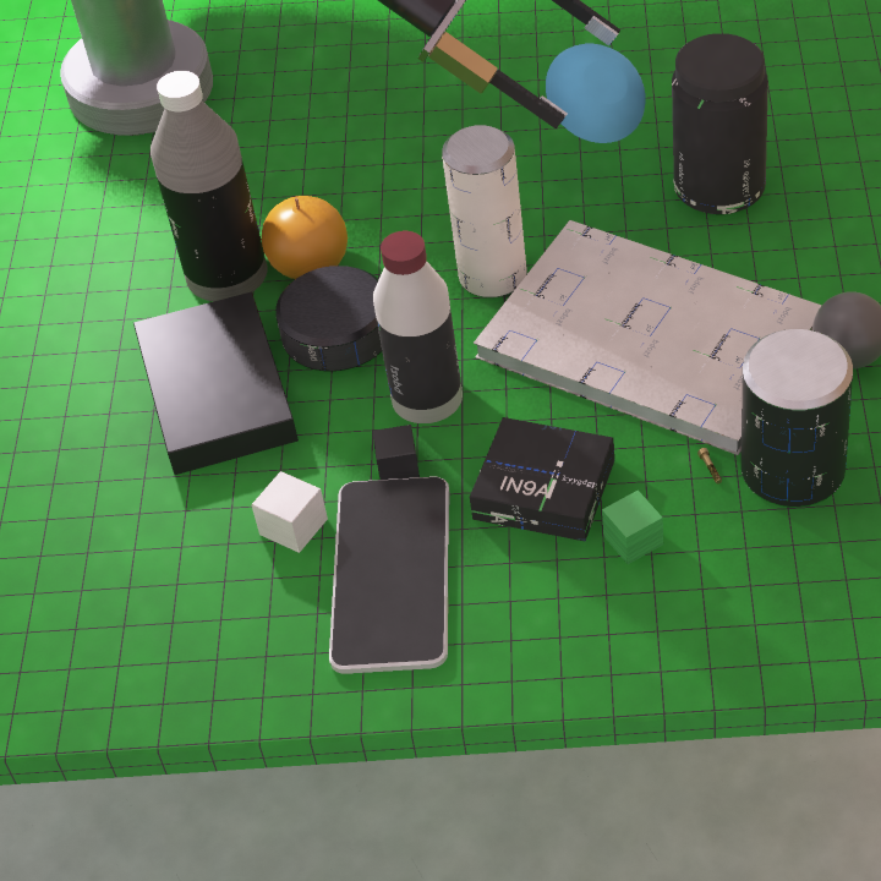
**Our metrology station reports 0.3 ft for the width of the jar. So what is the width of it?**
0.3 ft

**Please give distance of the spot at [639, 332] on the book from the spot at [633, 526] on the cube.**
0.8 ft

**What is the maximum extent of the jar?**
0.6 ft

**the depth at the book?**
6.3 ft

